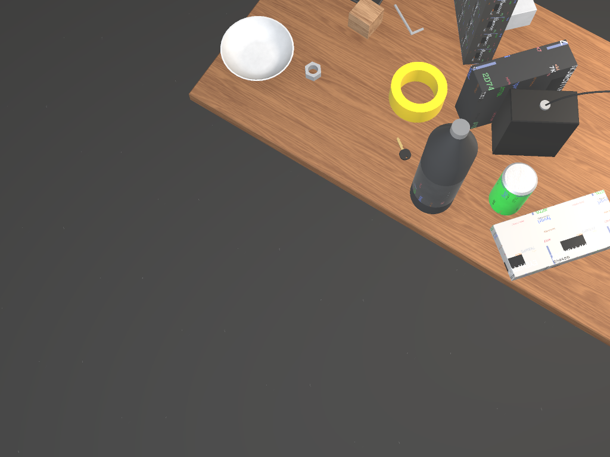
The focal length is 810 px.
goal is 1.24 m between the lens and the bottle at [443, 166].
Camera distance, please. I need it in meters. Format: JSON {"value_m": 1.39}
